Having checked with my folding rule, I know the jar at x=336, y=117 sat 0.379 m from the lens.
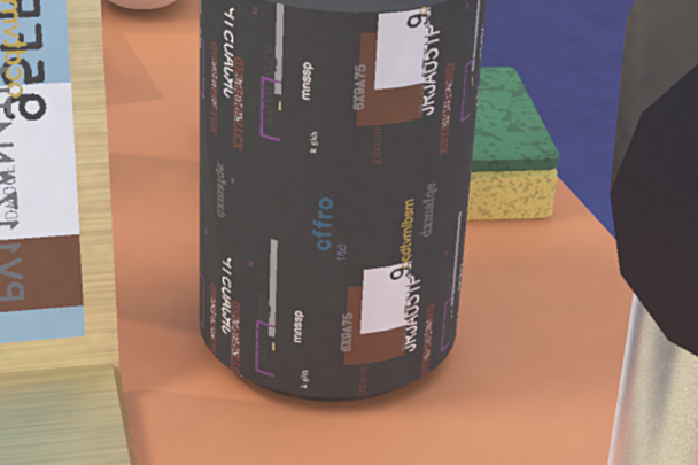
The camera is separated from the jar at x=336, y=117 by 0.379 m.
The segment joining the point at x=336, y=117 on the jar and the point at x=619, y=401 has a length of 0.125 m.
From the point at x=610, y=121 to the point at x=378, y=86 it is 1.842 m.
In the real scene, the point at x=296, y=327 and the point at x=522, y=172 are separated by 0.121 m, point to point.
